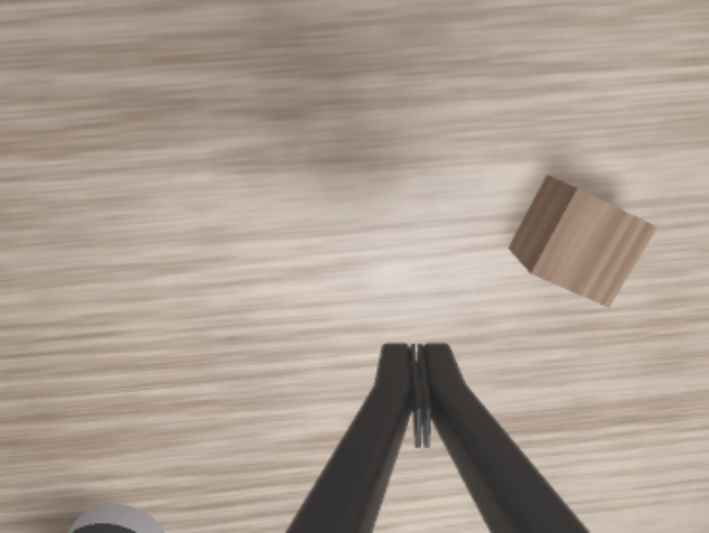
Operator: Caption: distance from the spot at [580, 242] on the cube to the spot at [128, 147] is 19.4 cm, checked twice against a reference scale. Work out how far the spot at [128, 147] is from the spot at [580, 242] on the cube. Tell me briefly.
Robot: No need to estimate: it's 19.4 cm.
